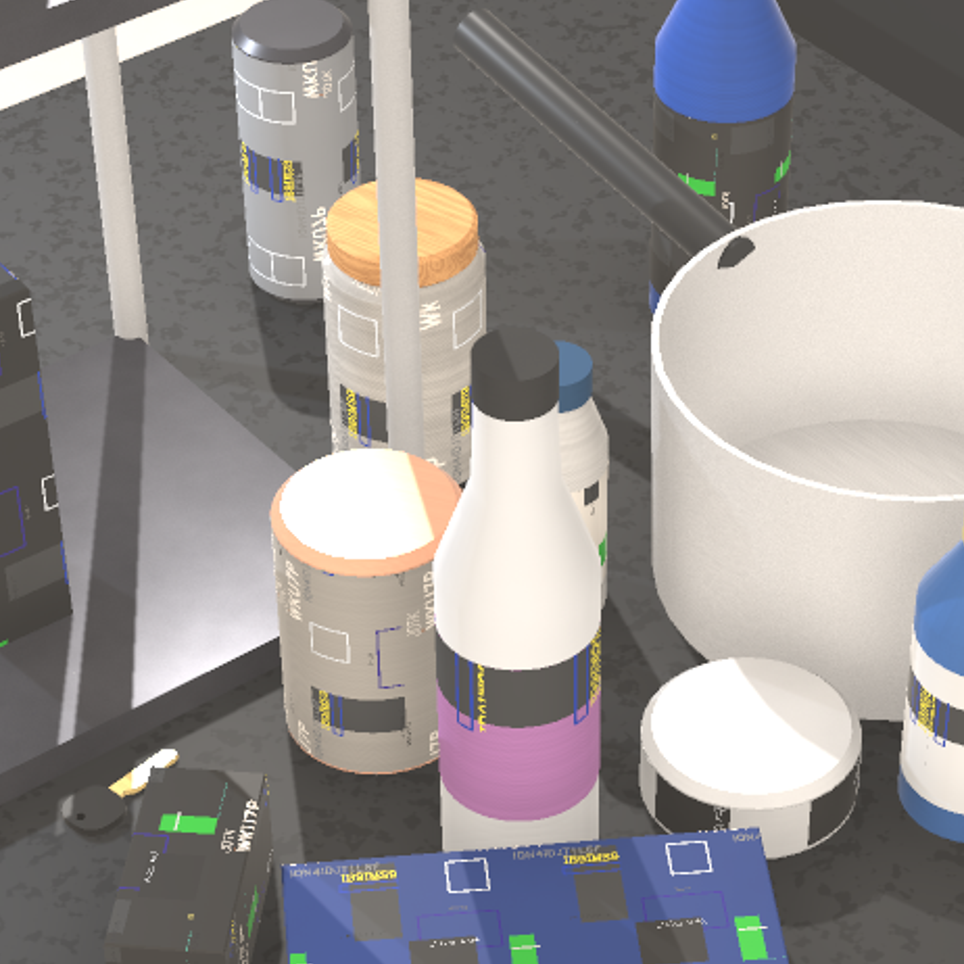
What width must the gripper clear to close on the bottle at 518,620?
5.8 cm.
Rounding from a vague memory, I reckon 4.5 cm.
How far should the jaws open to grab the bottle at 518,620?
5.8 cm.
